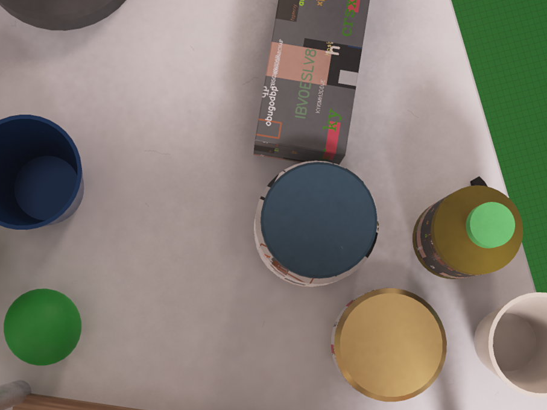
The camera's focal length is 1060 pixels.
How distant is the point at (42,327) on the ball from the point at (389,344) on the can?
256 millimetres
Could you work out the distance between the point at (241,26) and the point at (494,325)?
311 millimetres
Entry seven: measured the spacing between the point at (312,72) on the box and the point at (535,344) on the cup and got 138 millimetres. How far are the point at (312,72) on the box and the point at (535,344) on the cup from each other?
138 millimetres
